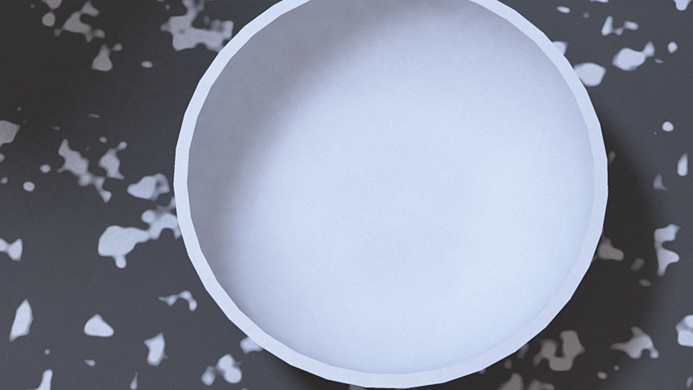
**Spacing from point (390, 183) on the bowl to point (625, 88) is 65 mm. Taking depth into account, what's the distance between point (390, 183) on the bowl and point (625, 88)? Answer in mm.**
65

